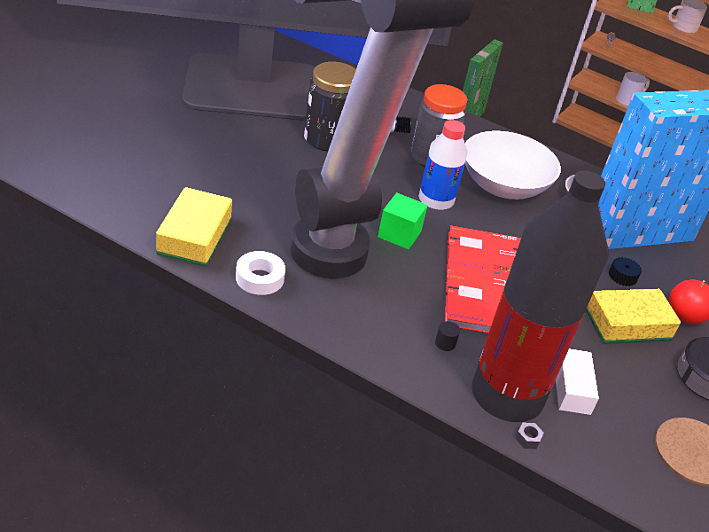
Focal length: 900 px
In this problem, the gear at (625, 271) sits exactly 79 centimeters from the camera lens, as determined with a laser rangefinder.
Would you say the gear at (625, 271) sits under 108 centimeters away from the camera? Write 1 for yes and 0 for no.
1
